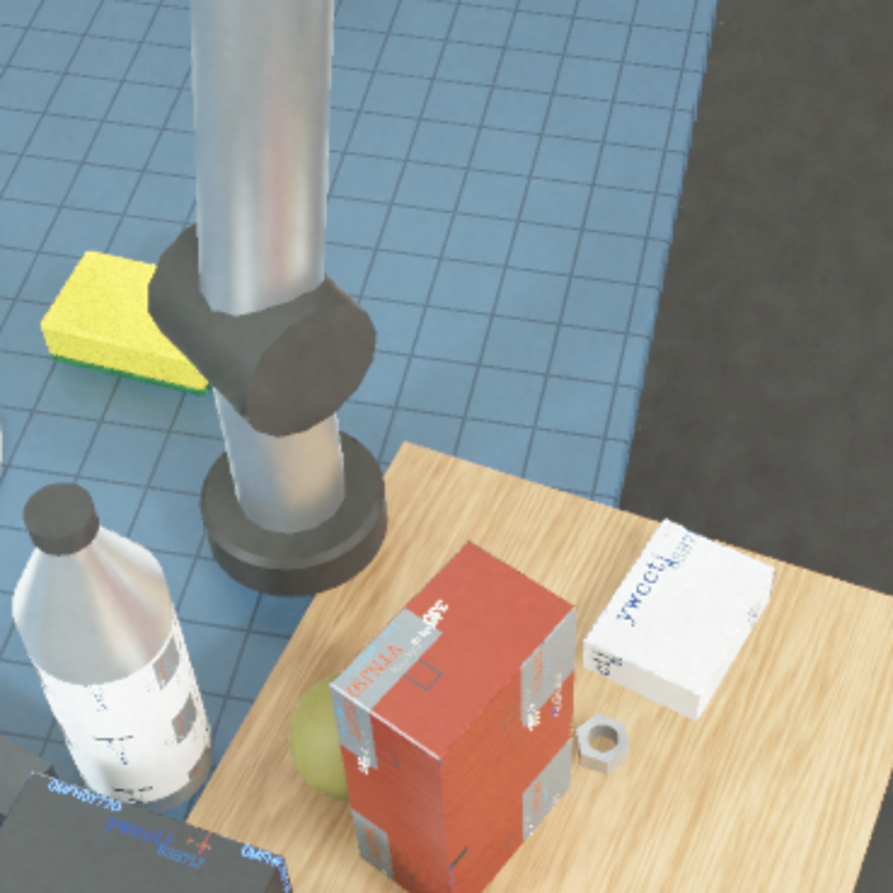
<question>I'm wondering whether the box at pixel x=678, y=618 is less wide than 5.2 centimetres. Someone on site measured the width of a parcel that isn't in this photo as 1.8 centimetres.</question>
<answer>no</answer>
